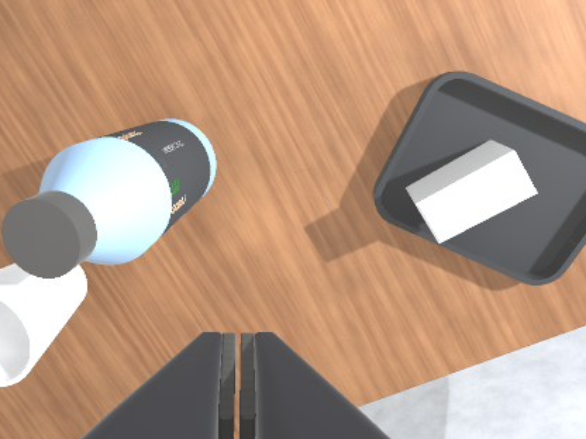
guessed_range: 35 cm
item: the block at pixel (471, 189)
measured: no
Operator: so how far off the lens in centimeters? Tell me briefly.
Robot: Maybe 25.4cm.
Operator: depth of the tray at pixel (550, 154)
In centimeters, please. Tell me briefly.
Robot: The camera is 28.6cm from the tray at pixel (550, 154).
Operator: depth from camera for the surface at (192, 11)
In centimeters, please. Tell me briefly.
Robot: 28cm or so.
